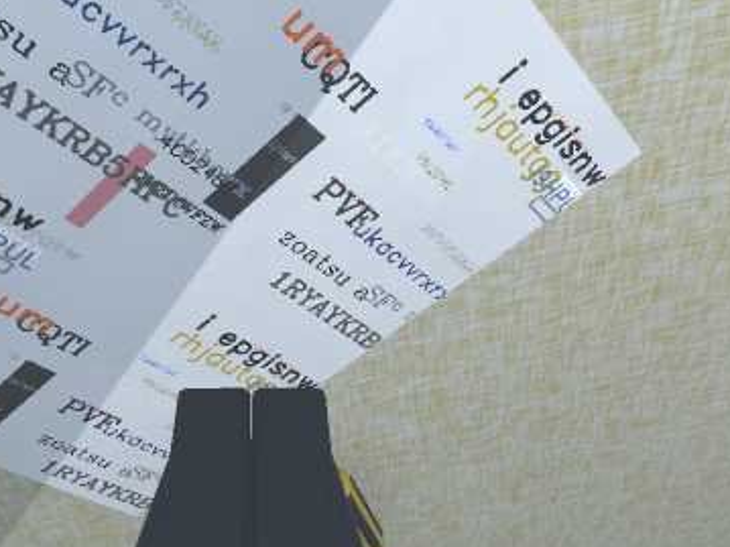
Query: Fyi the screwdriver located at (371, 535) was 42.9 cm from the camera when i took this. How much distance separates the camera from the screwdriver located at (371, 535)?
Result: 42.9 cm.
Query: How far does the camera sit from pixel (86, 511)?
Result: 38.7 cm.
